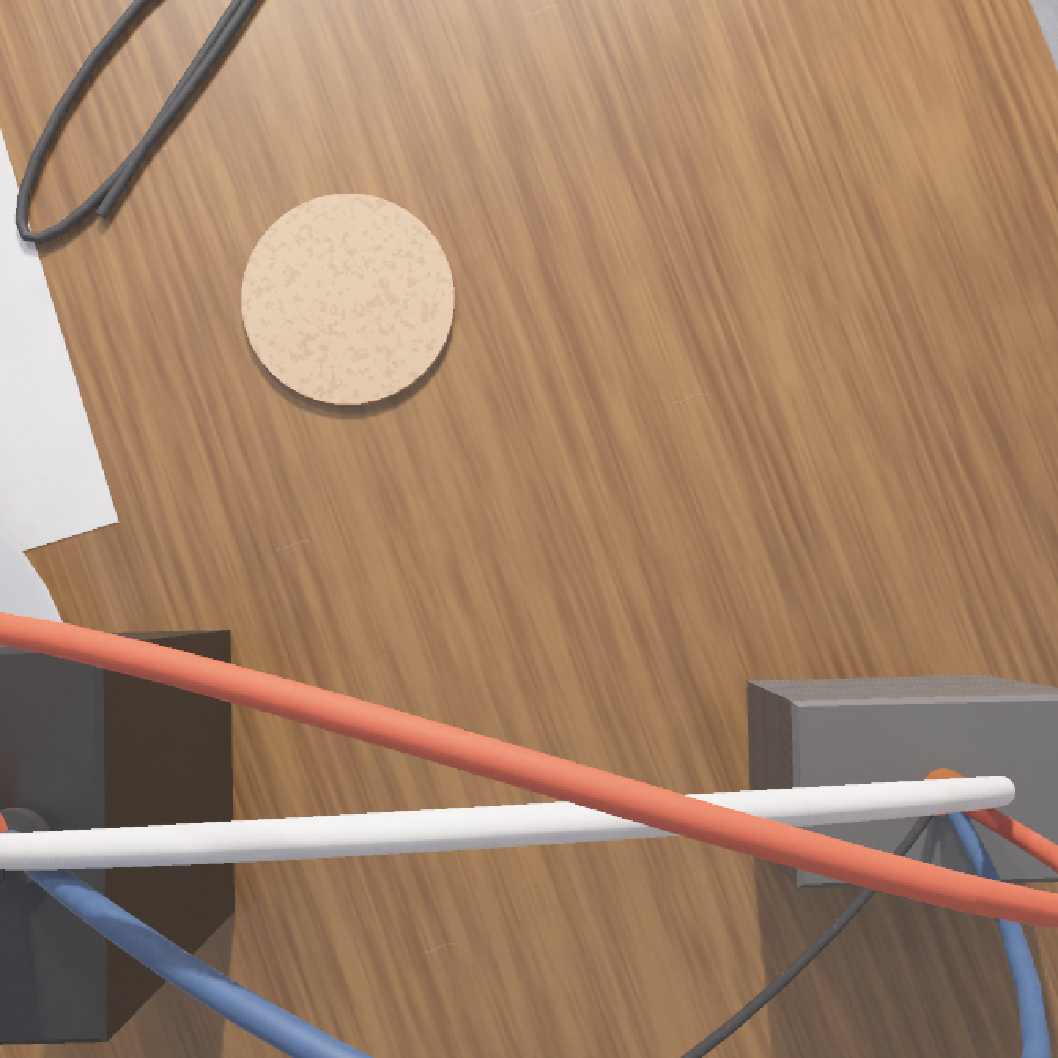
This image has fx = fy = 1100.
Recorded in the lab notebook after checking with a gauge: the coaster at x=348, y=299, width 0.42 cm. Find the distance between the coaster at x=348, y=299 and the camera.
approximately 47.8 cm

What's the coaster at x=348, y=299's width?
It looks closer to 9.3 cm, so I'd double-check that 0.42 cm.

